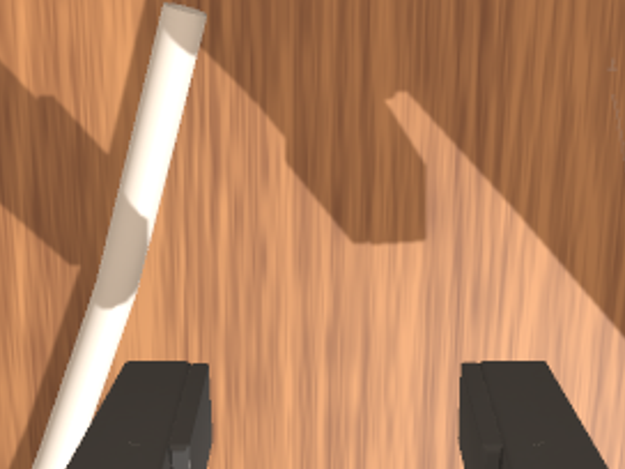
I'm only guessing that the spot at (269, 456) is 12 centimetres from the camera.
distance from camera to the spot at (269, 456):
15 centimetres.
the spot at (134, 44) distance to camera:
12.7 centimetres.
